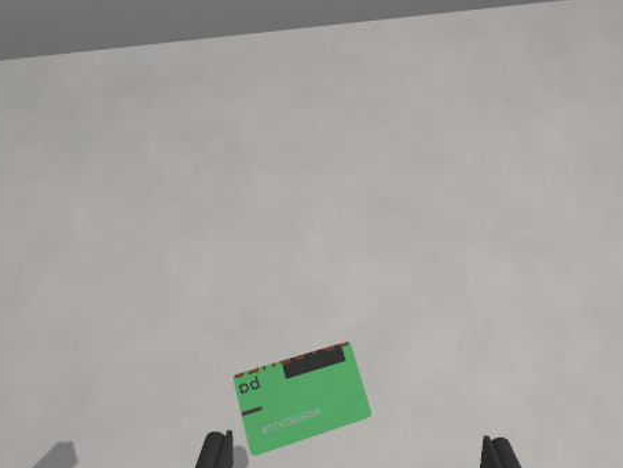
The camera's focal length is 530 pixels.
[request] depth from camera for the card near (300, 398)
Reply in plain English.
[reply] I'd estimate 0.367 m.
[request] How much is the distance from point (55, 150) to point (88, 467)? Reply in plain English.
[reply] Roughly 0.225 m in a straight line.
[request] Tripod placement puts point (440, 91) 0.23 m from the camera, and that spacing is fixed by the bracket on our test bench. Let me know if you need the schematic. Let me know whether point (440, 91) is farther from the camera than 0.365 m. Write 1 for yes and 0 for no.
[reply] 0
